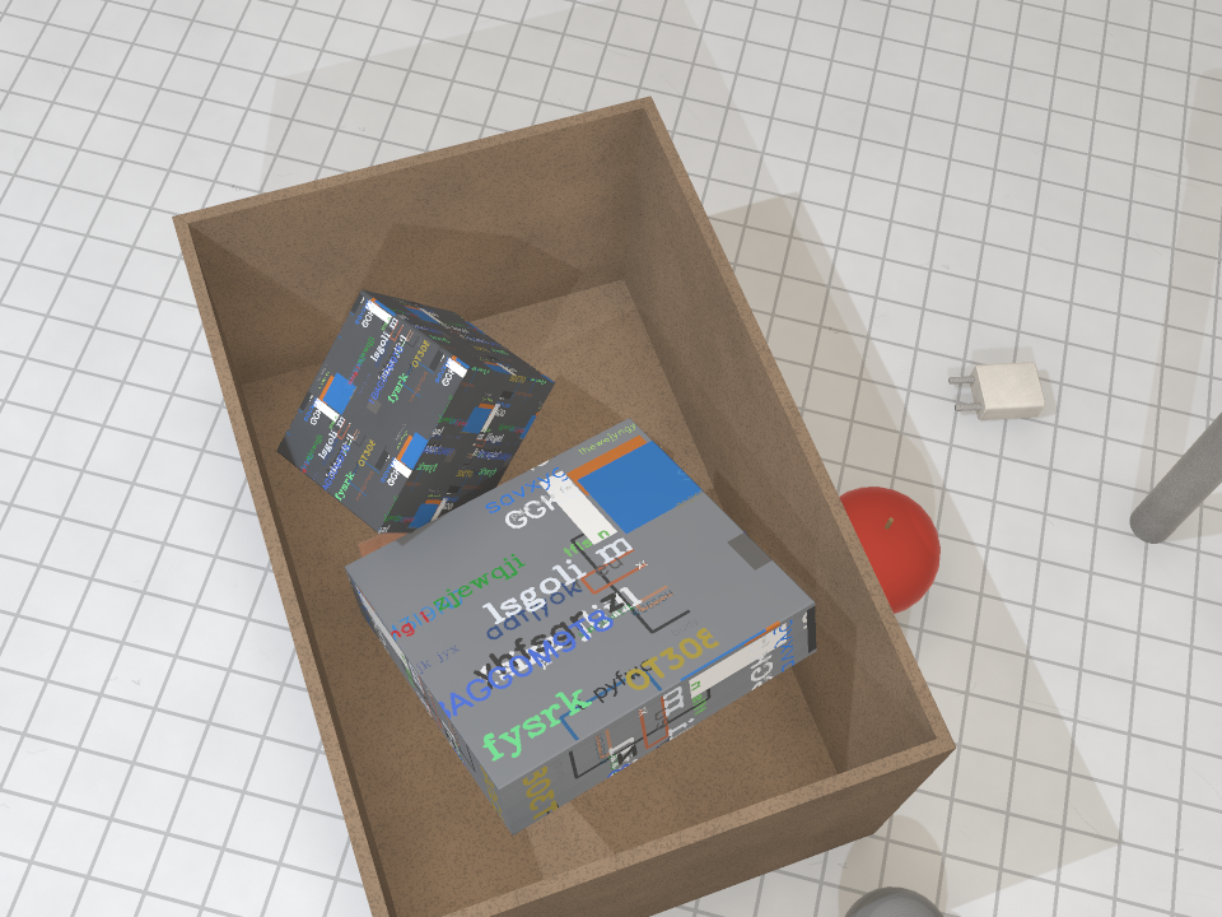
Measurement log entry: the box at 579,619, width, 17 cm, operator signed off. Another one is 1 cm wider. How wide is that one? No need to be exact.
18 cm.

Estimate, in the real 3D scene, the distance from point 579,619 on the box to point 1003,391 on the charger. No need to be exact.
36 cm.

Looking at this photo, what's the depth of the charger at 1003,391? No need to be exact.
92 cm.

